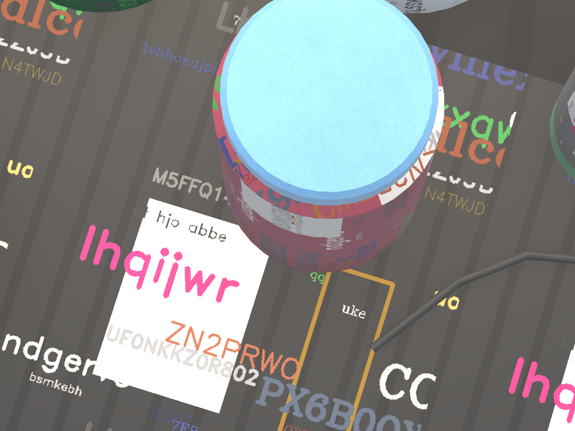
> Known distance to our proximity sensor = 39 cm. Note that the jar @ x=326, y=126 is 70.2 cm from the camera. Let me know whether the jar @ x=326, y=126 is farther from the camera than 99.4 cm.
no
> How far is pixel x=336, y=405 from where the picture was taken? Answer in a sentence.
In camera coordinates, pixel x=336, y=405 has a depth of 84.3 cm.
